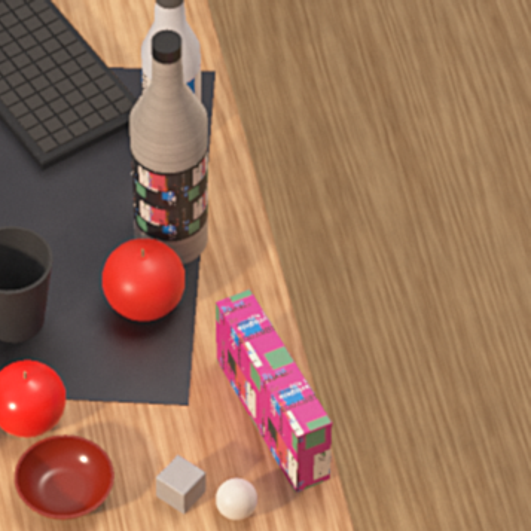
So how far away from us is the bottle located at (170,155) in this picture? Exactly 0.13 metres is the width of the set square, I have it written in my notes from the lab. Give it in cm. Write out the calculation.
Physical span ≈ 7.4 cm
Endpoints: (131, 148), (206, 145)
Span in pixels = √((206 - 131)² + (148 - 145)²) = 75 px
Focal length ≈ 3200 px
Distance from the camera = focal length · physical span / span in pixels = 3200 · 7.4 / 75 = 315.7 cm
